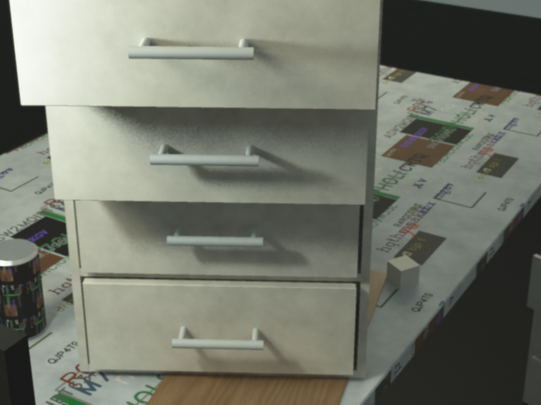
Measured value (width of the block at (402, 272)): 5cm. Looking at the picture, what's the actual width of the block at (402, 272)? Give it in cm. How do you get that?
True size ≈ 5.0 cm (as stated)
There's nothing to calculate: the width is 5.0 cm.
